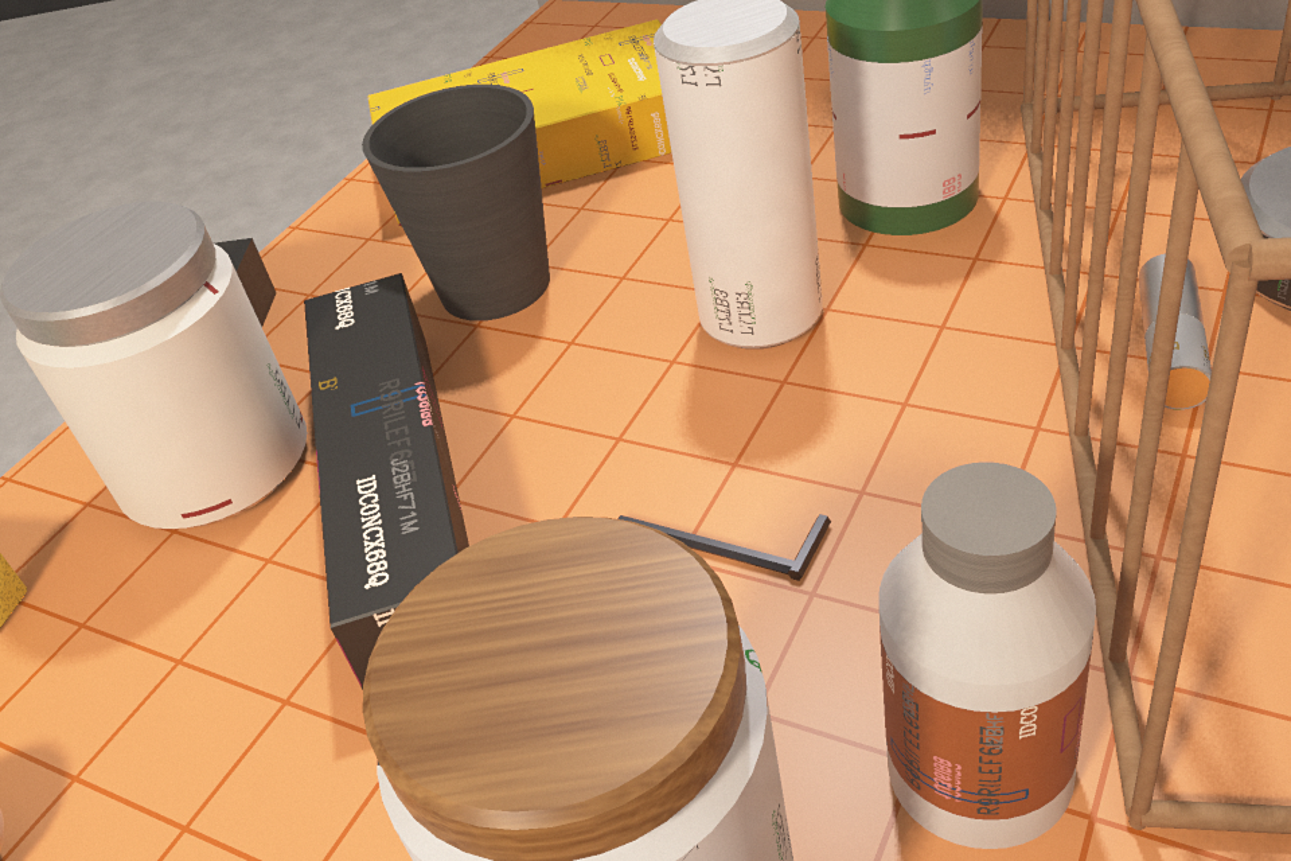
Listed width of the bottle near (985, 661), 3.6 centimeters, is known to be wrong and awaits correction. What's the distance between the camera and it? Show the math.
Actual span ≈ 4.9 cm
Edge pixels: (881, 655), (1089, 655)
Apparent span = 1089 - 881 = 208 px
Focal length ≈ 1220 px
Depth = focal length · actual span / apparent span = 1220 · 4.9 / 208 = 28.7 cm
